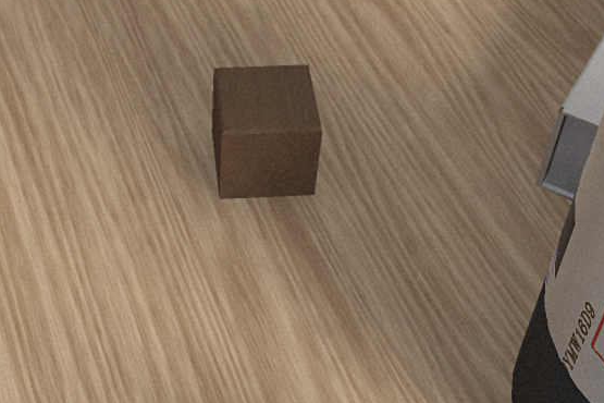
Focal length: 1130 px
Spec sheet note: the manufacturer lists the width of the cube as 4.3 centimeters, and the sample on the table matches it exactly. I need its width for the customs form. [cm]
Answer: 4.3 centimeters wide.
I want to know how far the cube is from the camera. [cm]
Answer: 43.5 centimeters from the camera.
